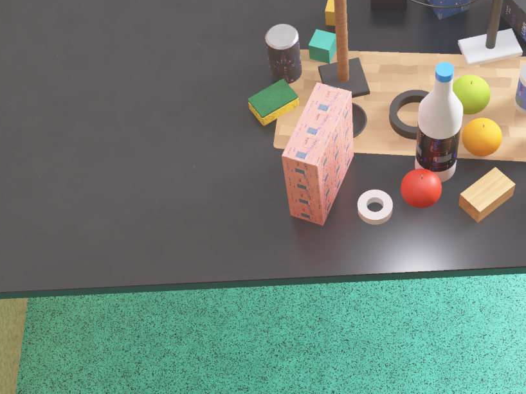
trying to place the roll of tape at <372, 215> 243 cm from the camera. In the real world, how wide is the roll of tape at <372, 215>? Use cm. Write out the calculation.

Distance from the camera ≈ 175.2 cm
Edges: (357, 207), (392, 207)
Size in pixels = 392 - 357 = 35 px
Focal length ≈ 940 px
Physical size = distance from the camera * size in pixels / focal length = 175.2 * 35 / 940 = 6.5 cm
